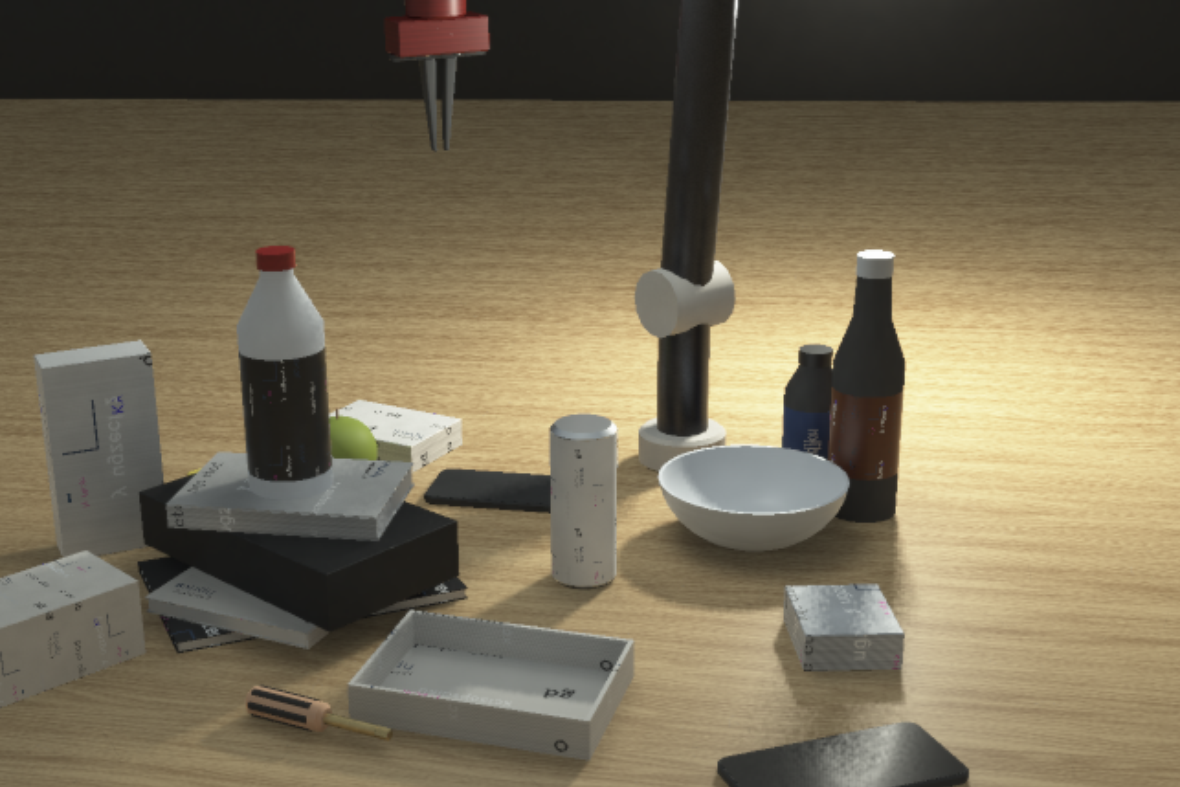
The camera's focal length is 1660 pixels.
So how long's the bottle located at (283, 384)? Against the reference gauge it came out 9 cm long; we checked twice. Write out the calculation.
Physical span ≈ 9.0 cm (as stated)
Answer: 9.0 cm
